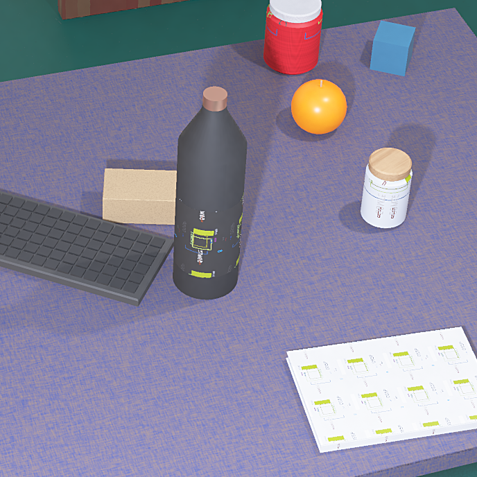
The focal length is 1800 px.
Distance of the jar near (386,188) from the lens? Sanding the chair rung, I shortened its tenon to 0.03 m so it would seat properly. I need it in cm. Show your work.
Physical span ≈ 11.4 cm
Opposite edges: (380, 227), (392, 147)
Apparent span = sqrt((392 - 380)^2 + (227 - 147)^2) = 81 px
Depth = focal length * physical span / apparent span = 1800 * 11.4 / 81 = 253.3 cm
